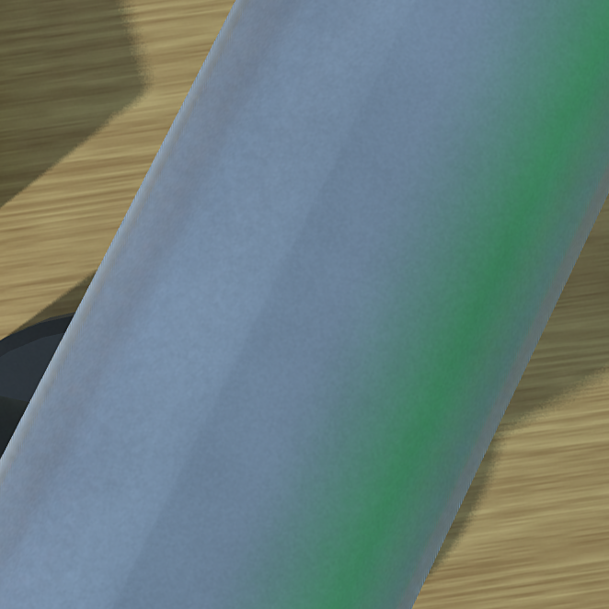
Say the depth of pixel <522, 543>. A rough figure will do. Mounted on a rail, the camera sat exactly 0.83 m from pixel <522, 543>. 0.83 m.
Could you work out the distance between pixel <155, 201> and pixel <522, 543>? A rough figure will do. It comes to 0.39 m.
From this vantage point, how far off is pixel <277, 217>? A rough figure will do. It's 0.45 m away.
